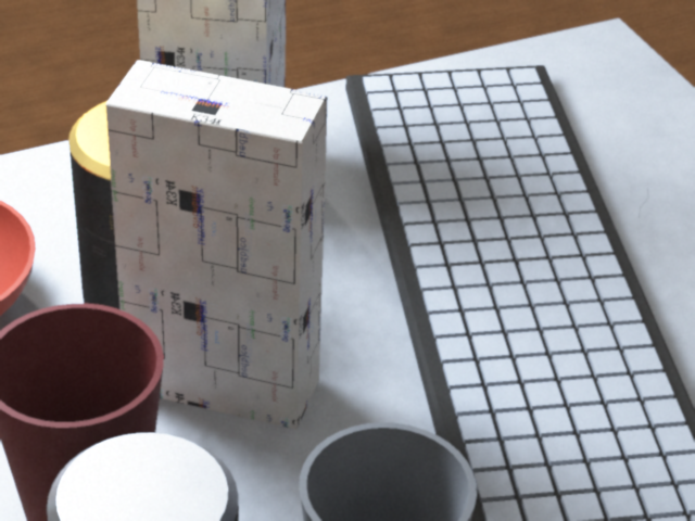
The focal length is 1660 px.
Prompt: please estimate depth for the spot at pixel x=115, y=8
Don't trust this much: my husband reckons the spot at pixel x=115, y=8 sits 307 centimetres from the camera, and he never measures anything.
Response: 242 centimetres

